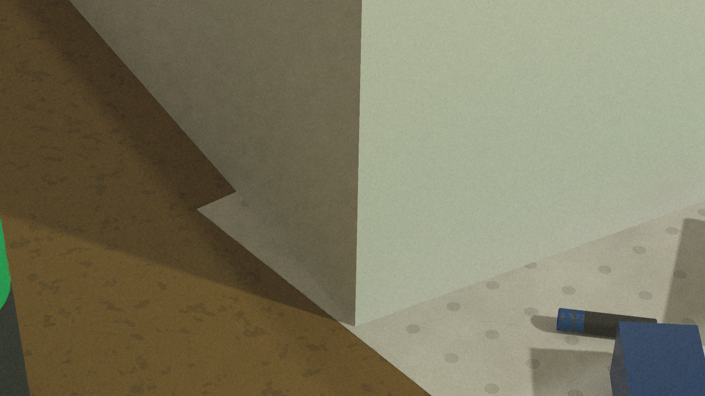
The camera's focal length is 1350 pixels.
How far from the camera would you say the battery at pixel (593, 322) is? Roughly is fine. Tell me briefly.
61 cm.

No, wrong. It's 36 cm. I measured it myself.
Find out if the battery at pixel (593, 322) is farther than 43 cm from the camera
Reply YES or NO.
NO

